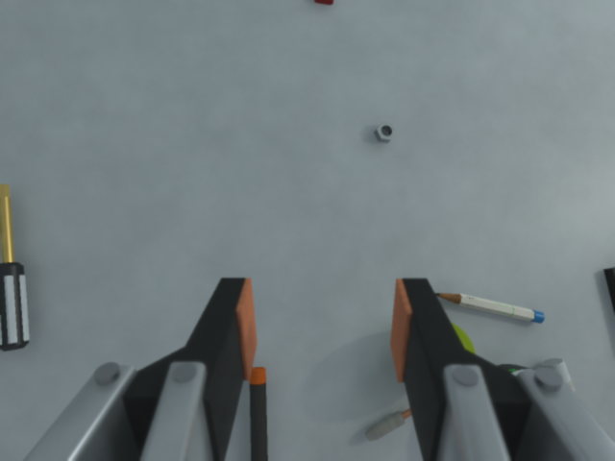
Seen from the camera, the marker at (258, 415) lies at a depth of 31 cm.
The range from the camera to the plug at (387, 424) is 32.9 cm.
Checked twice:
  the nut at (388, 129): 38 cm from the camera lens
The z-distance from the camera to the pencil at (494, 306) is 36.6 cm.
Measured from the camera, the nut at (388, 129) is 38 cm away.
